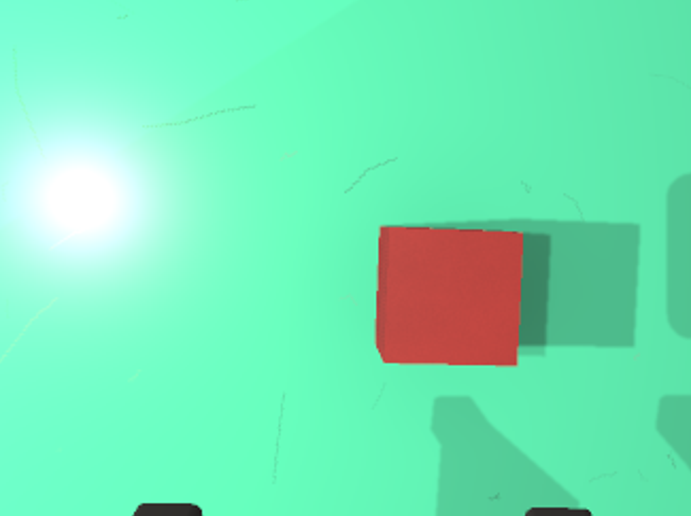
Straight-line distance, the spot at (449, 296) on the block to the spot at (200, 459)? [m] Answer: They're about 0.102 m apart.
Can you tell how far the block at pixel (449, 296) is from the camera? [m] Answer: The block at pixel (449, 296) sits about 0.241 m away.
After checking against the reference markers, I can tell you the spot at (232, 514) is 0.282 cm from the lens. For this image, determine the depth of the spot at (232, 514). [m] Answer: It looks closer to 0.282 m, so I'd double-check that 0.282 cm.
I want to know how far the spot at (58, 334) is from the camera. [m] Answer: About 0.277 m from the camera.
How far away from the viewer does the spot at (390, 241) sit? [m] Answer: Estimated at 0.24 m.
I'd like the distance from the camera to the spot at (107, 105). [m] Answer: Depth: 0.274 m.
